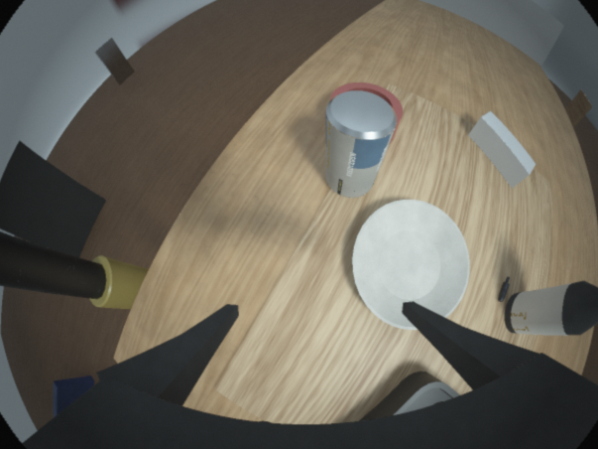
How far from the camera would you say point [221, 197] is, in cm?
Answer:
About 30.3 centimetres
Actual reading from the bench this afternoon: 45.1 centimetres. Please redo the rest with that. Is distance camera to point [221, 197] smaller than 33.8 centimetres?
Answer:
Nope
